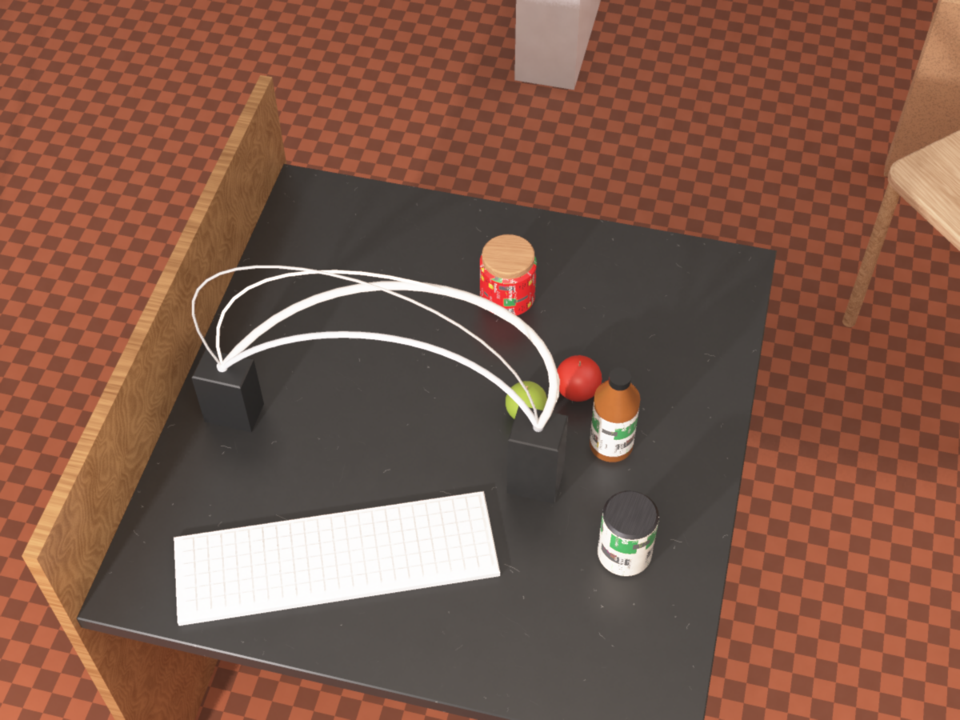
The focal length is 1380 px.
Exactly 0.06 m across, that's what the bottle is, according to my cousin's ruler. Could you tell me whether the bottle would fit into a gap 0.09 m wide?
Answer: Yes.
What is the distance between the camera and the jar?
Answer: About 2.05 m.
